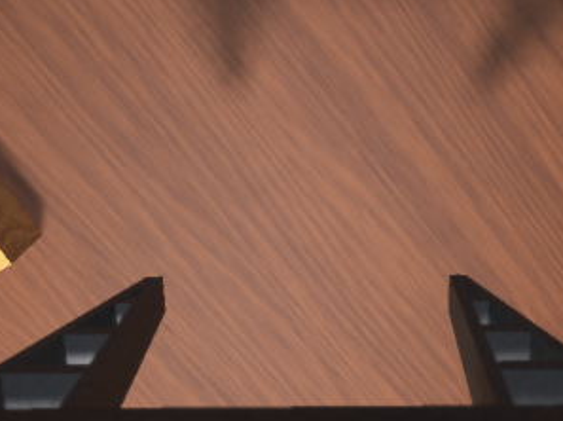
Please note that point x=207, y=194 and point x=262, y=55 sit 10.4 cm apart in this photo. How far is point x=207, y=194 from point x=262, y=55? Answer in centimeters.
10.4 cm, as you mentioned.
